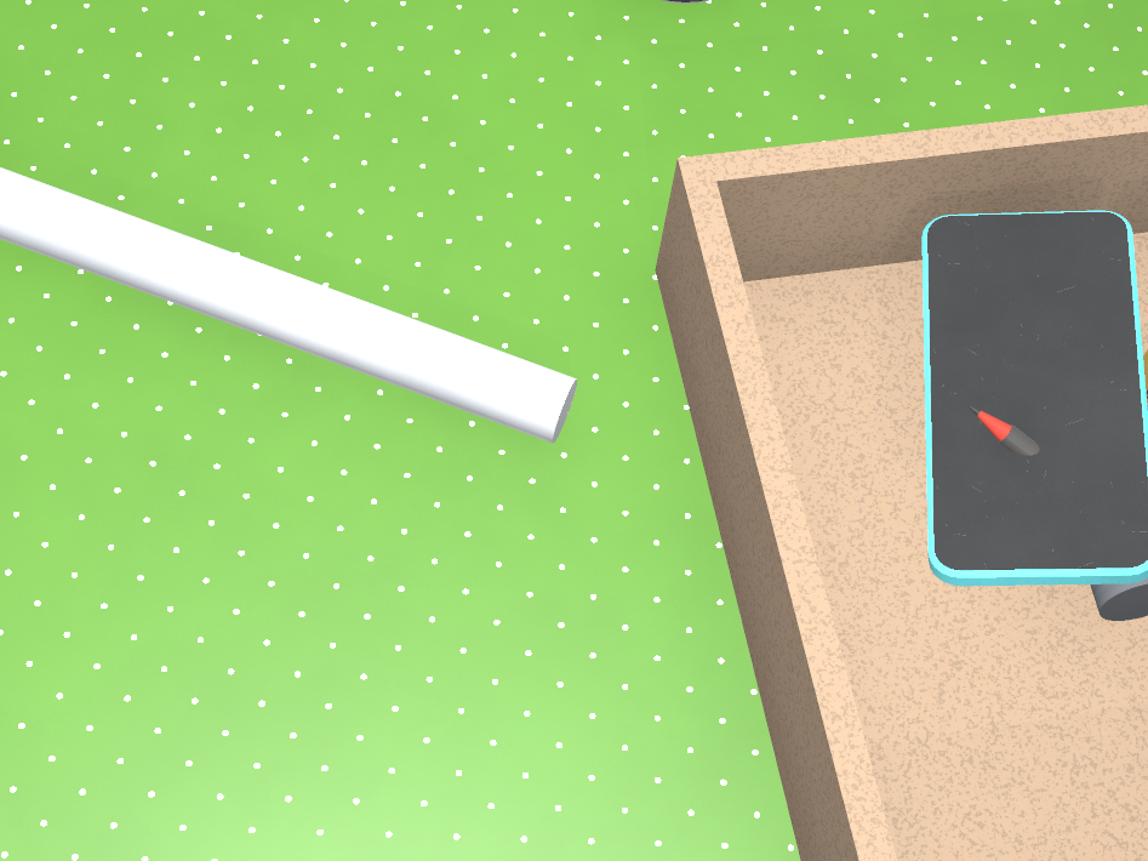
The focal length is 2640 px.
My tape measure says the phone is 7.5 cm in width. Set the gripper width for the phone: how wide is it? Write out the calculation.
Real size = 7.5 cm (from the question)
There's nothing to calculate: the width is 7.5 cm.
